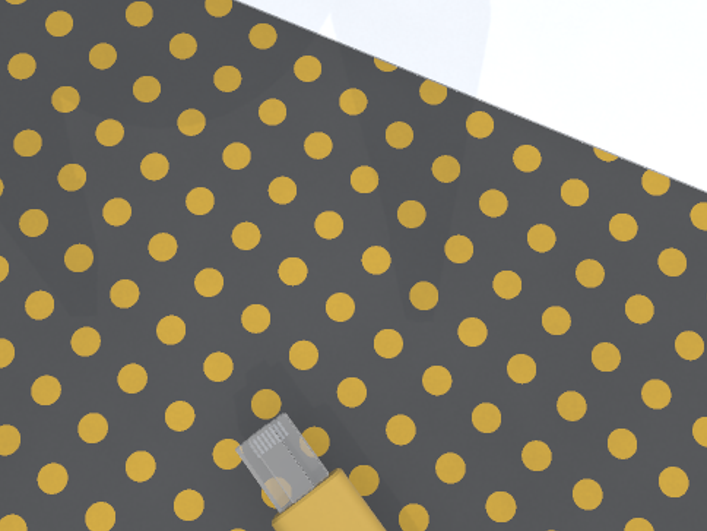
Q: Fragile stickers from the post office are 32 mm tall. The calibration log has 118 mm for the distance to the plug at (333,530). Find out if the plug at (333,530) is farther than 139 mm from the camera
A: no
